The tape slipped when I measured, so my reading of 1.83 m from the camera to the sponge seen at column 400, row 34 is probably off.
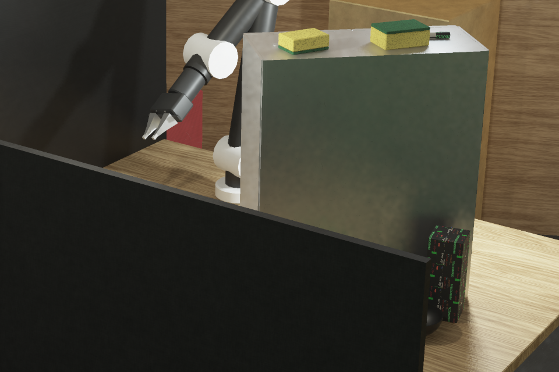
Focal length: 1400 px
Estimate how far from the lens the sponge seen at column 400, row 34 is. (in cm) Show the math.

True size ≈ 12.2 cm
Opposite edges: (370, 37), (429, 31)
Size in the image = √((429 − 370)² + (37 − 31)²) = 59 px
Depth = focal length × true size ÷ size in the image = 1400 × 12.2 ÷ 59 = 289.5 cm
